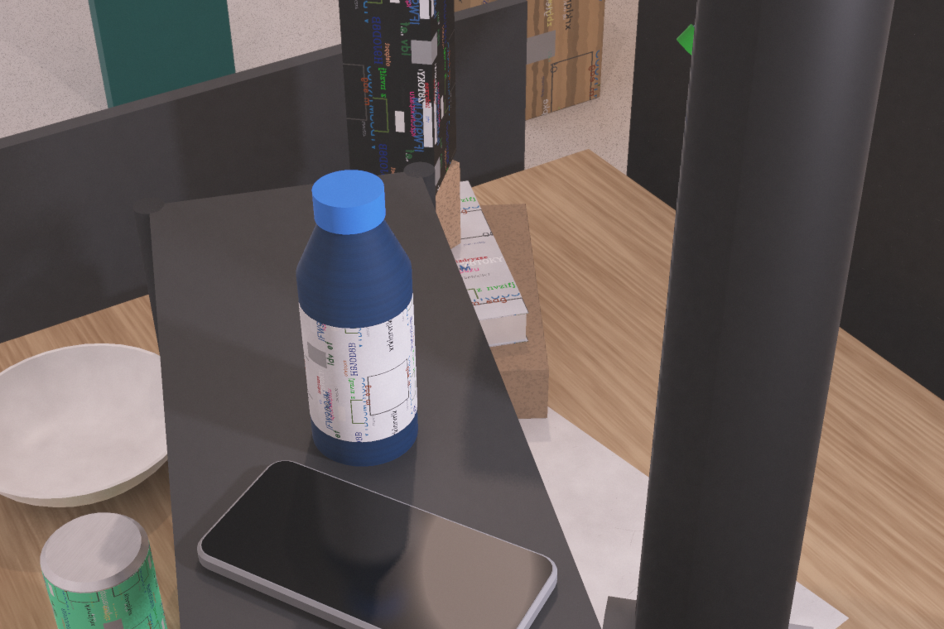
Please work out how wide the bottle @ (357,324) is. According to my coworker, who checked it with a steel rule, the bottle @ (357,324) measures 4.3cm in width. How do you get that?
Physical size = 4.3 cm (given)
No estimate is needed, so the answer is 4.3 cm.
